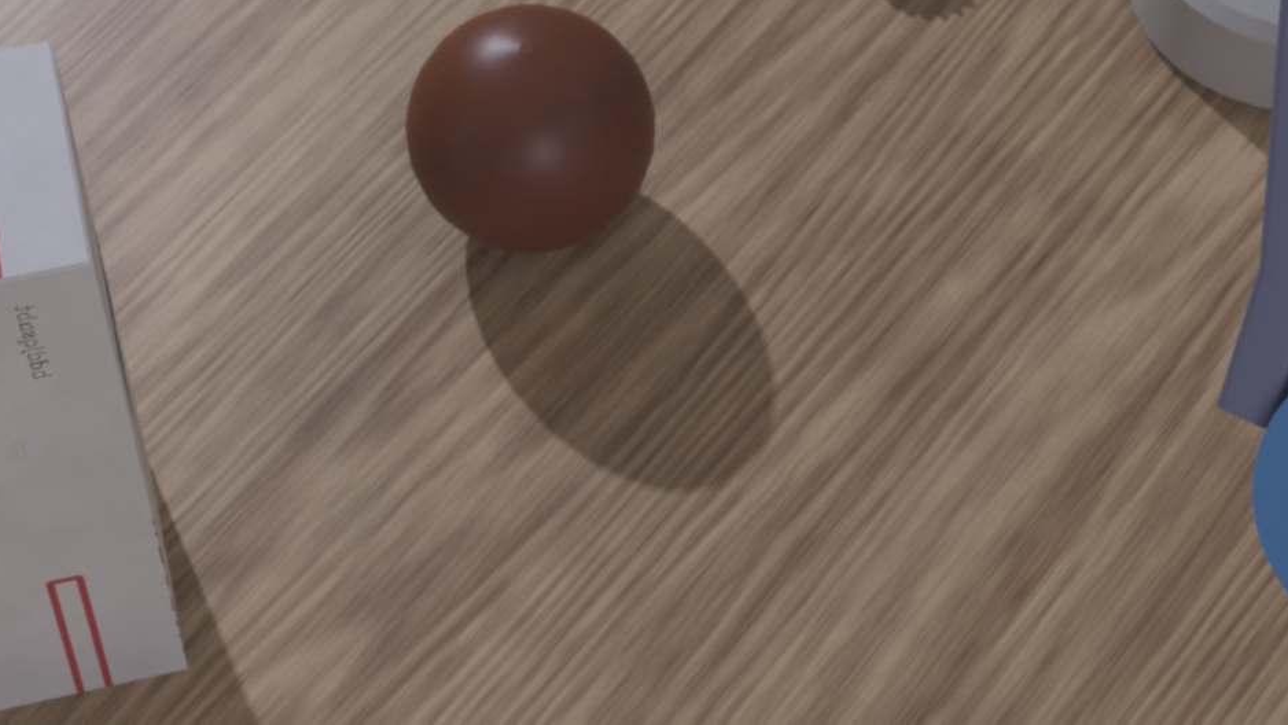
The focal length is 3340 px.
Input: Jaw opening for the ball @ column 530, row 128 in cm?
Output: approx. 6.5 cm
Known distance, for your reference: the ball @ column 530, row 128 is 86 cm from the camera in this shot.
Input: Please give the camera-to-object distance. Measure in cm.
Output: 86 cm
